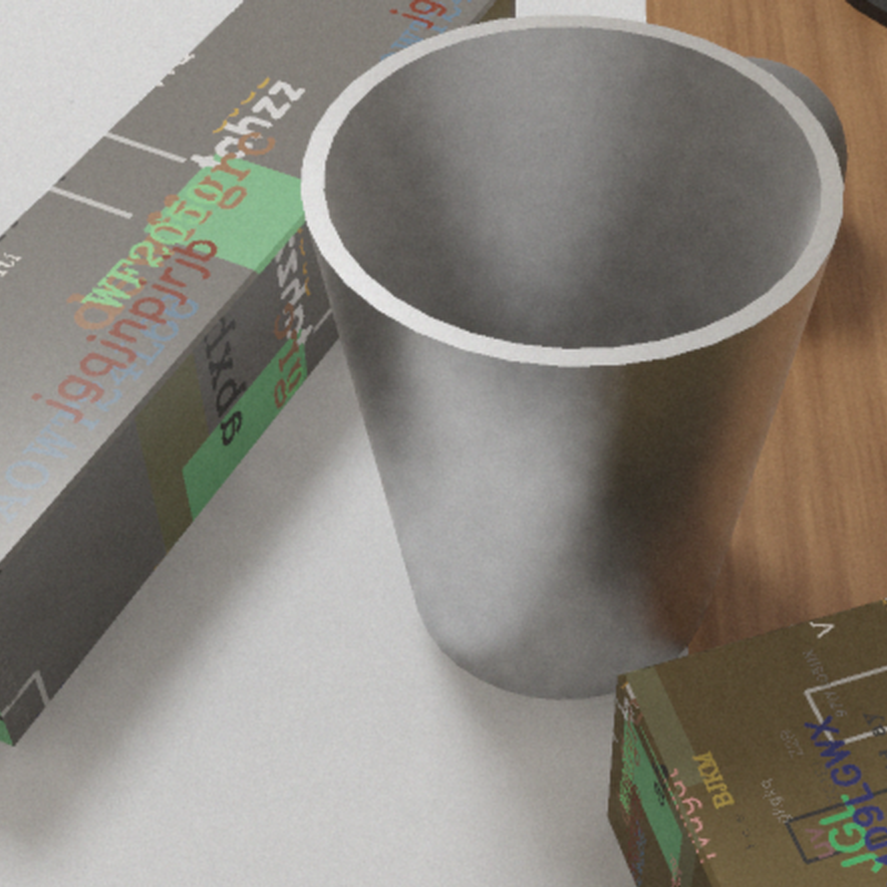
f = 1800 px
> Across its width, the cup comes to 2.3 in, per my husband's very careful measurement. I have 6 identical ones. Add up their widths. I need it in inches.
That comes to 13.8 in.
